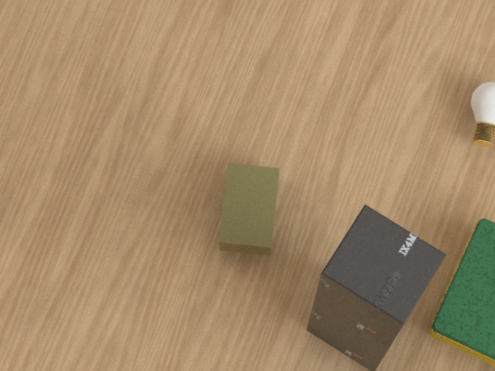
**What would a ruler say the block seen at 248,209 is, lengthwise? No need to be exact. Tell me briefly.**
Maybe 0.05 m.

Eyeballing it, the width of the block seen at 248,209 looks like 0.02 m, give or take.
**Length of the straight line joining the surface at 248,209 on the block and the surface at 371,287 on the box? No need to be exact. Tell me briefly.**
Somewhere around 0.19 m.

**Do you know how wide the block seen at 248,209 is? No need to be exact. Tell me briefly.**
Somewhere near 0.03 m.

